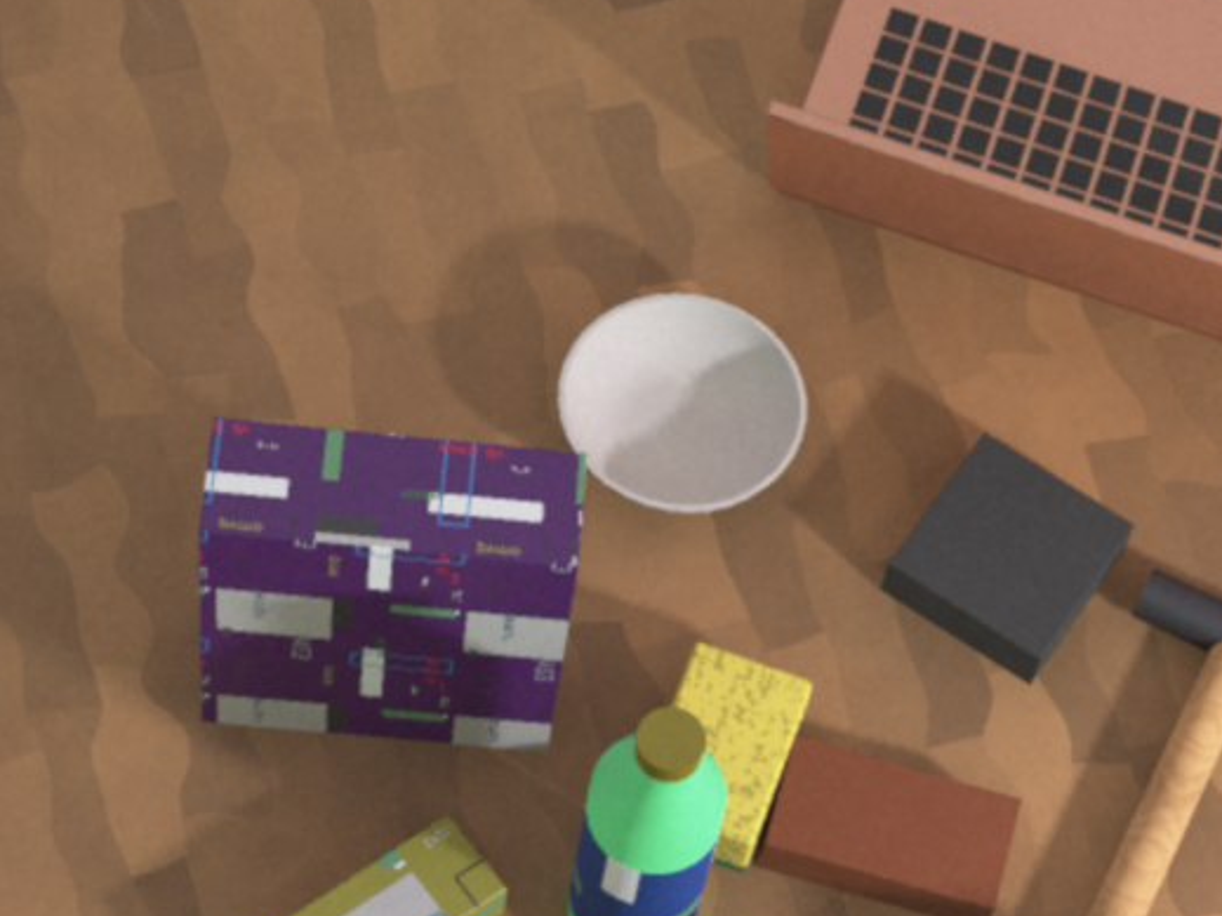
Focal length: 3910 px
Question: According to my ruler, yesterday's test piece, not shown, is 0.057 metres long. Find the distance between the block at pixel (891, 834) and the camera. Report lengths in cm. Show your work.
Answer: Actual size ≈ 11.1 cm
Opposite edges: (778, 801), (1005, 865)
Apparent size = √((1005 - 778)² + (865 - 801)²) = 236 px
Distance = focal length × actual size / apparent size = 3910 × 11.1 / 236 = 183.9 cm
